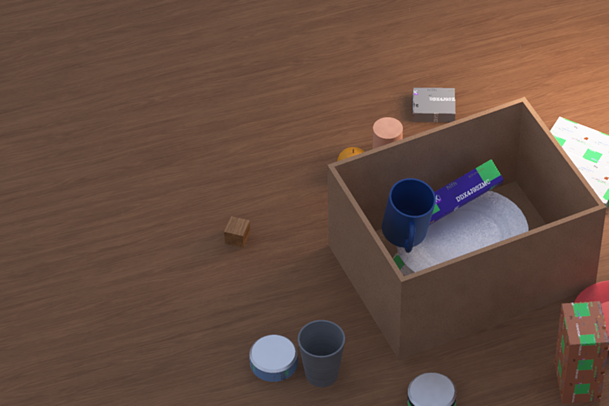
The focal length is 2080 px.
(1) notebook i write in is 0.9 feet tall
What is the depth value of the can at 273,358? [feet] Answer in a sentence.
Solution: It's 12 feet away.
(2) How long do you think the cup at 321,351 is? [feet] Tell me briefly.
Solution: around 0.4 feet
